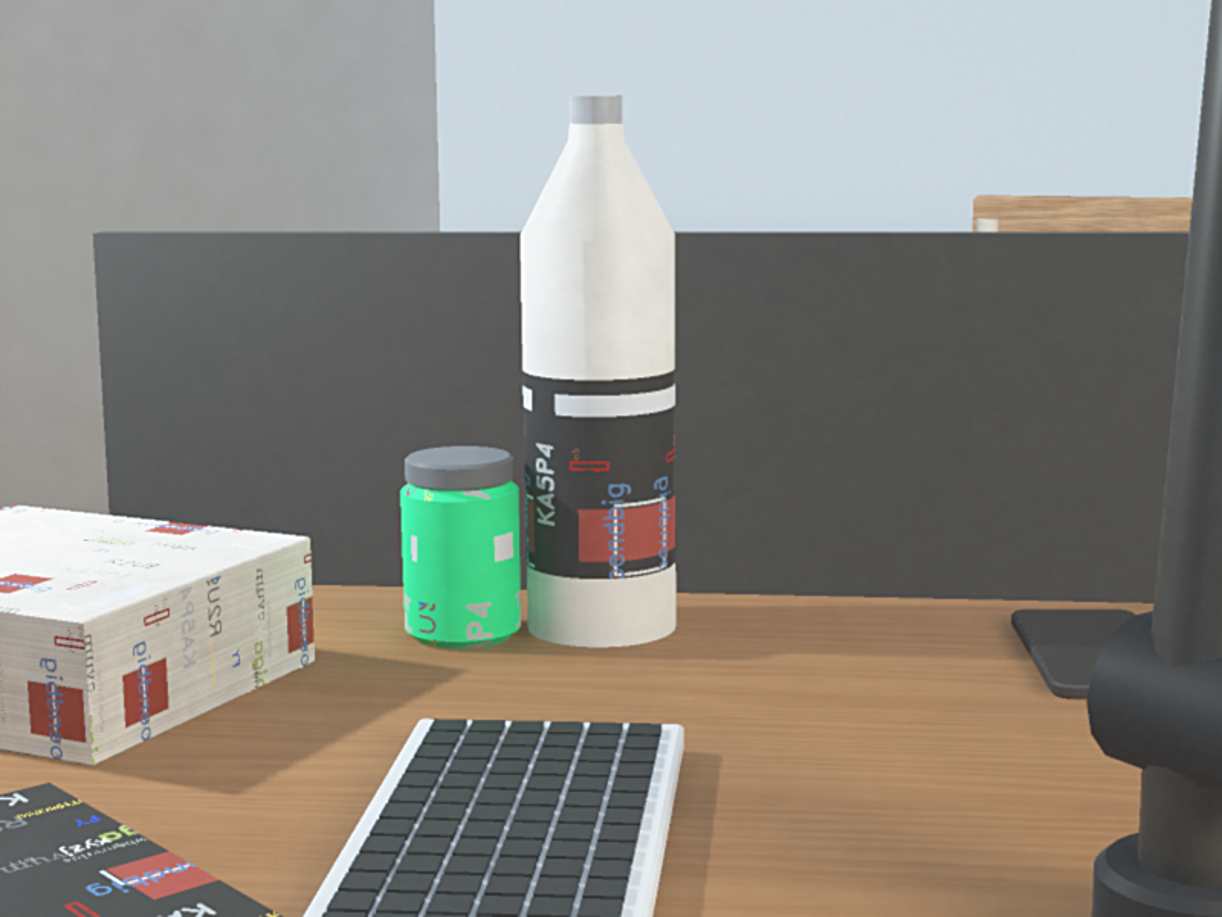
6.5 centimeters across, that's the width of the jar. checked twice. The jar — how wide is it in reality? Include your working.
Real size ≈ 6.5 cm (given)
So the width is 6.5 cm.
